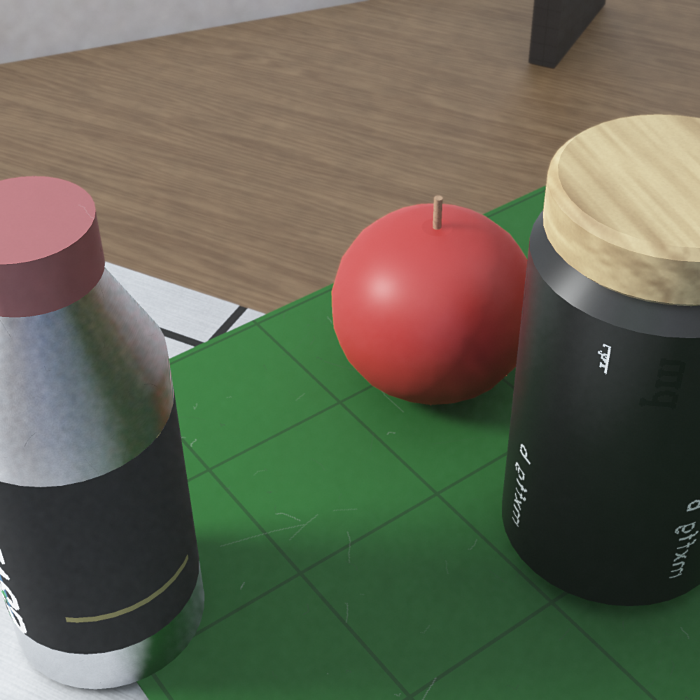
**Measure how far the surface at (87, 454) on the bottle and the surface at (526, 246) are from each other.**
Measured in 3D, the distance from the surface at (87, 454) on the bottle to the surface at (526, 246) is 232 millimeters.

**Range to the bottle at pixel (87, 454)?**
Along the camera's viewing axis, the bottle at pixel (87, 454) is 249 millimeters out.

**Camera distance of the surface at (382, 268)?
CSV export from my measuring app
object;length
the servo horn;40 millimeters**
Along the camera's viewing axis, the surface at (382, 268) is 345 millimeters out.

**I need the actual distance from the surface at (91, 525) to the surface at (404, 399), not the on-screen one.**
Taking depth into account, the surface at (91, 525) and the surface at (404, 399) are 126 millimeters apart.

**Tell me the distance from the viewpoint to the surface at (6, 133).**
The camera is separated from the surface at (6, 133) by 2323 millimeters.

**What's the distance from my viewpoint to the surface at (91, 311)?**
Along the camera's viewing axis, the surface at (91, 311) is 243 millimeters out.

